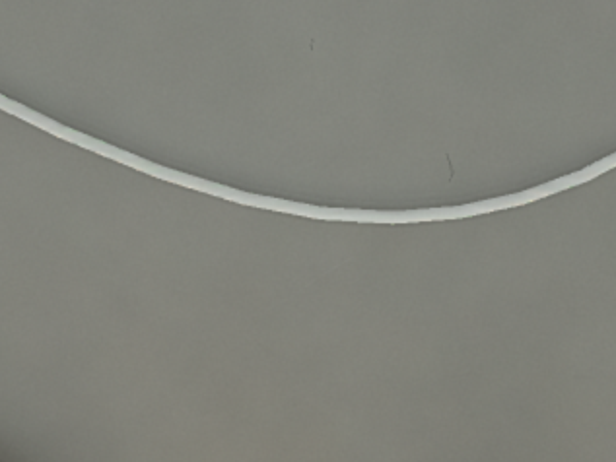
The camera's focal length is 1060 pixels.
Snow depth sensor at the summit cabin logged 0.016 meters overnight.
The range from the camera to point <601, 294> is 0.431 meters.
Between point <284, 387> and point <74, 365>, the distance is 0.09 meters.
